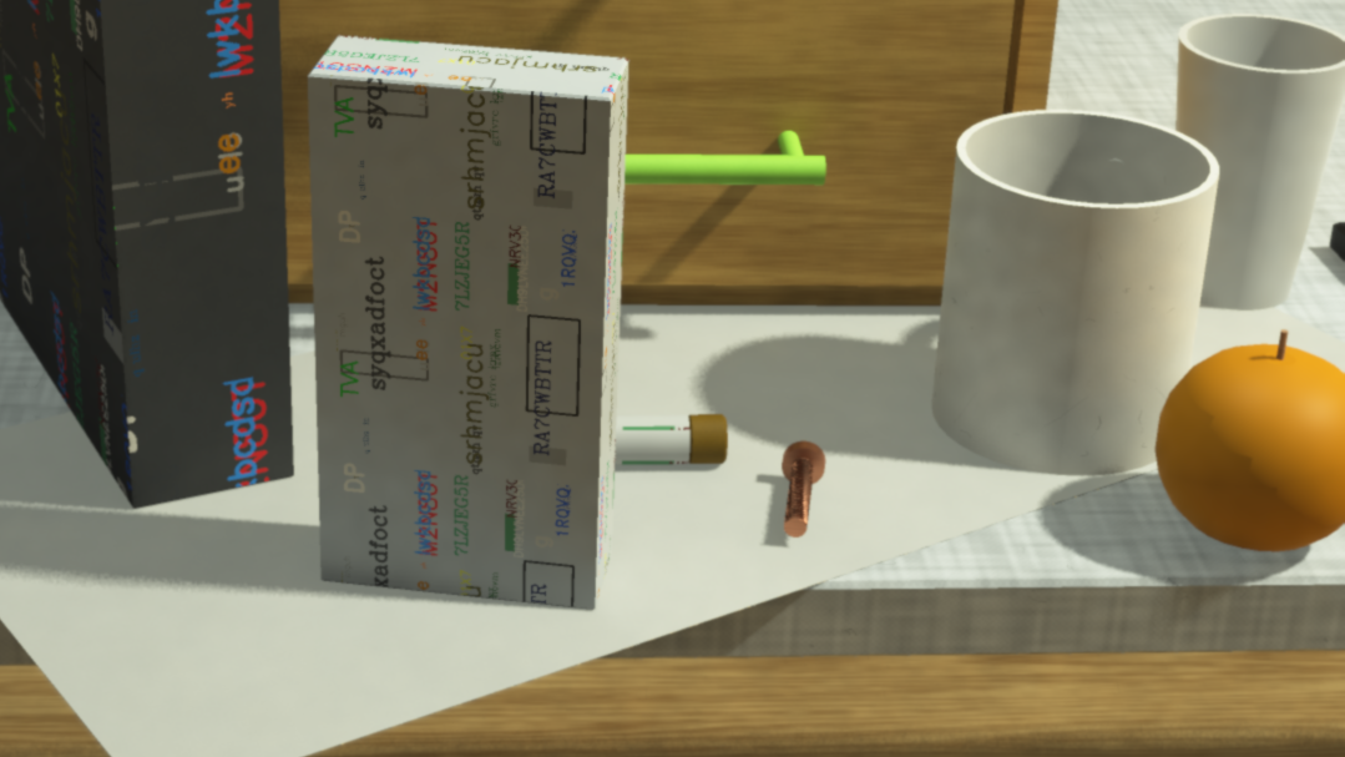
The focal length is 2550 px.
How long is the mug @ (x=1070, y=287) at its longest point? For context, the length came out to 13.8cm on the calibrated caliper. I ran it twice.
13.8cm
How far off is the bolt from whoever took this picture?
~87.9cm
